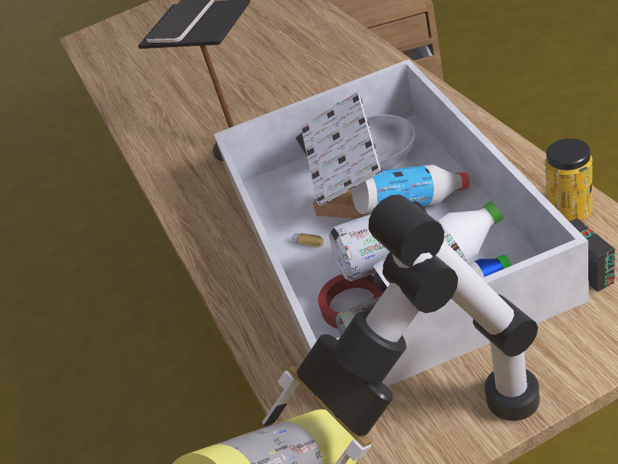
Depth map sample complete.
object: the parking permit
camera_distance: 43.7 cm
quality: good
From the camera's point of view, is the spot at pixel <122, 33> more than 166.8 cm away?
Yes

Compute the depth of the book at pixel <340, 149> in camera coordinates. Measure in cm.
134.9 cm

